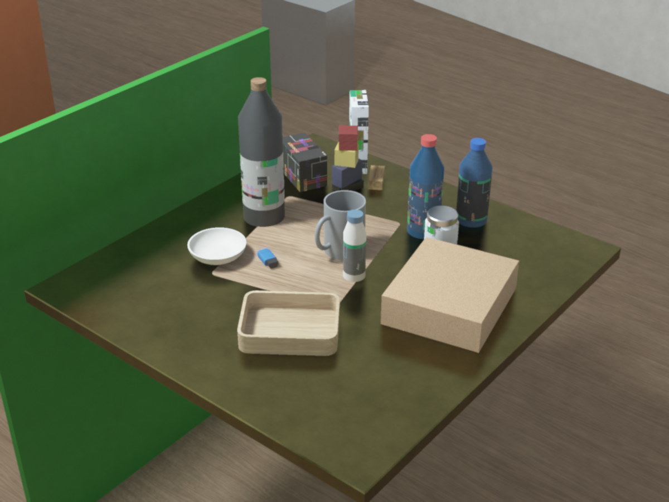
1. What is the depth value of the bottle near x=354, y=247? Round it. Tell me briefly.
The bottle near x=354, y=247 is at a depth of 1.9 m.
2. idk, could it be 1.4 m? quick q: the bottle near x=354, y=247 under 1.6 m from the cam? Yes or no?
no
